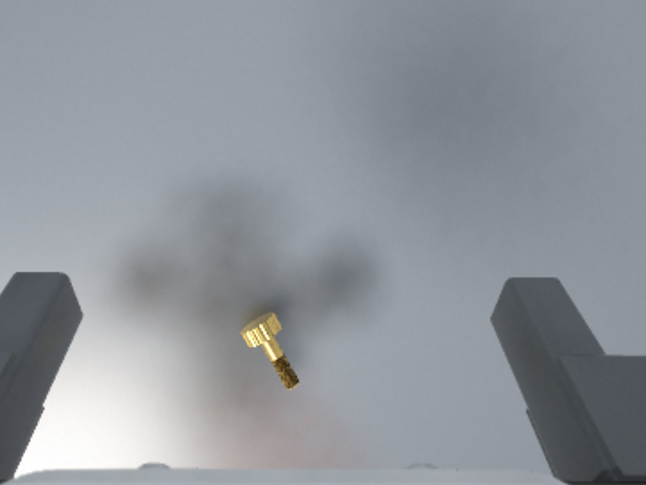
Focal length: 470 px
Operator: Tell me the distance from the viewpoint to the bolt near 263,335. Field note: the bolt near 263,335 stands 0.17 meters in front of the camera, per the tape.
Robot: 0.17 meters.
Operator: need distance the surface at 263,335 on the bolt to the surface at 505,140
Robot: Approximately 0.13 meters.
